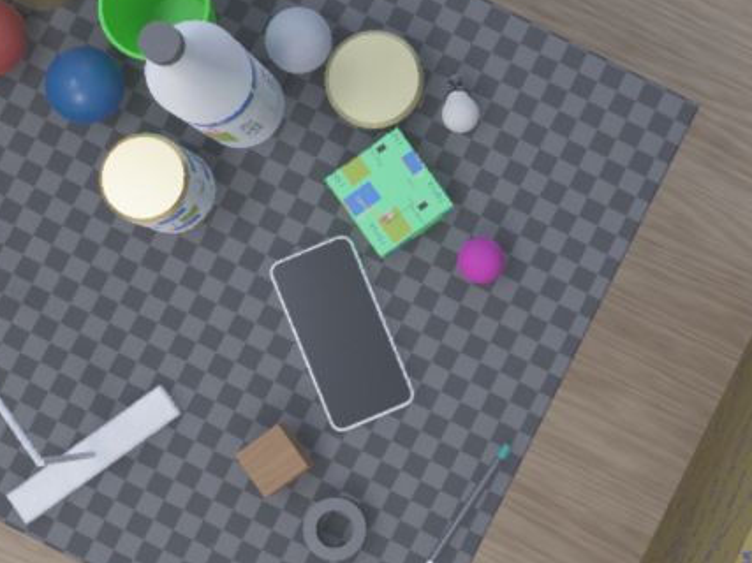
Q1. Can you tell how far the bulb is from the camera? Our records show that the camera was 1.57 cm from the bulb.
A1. 1.57 cm can't be right. It looks like about 1.57 metres.

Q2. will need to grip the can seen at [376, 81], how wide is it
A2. 0.09 metres.

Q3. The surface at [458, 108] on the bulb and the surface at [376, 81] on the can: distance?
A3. 0.07 metres.

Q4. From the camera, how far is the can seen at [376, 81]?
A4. 1.57 metres.

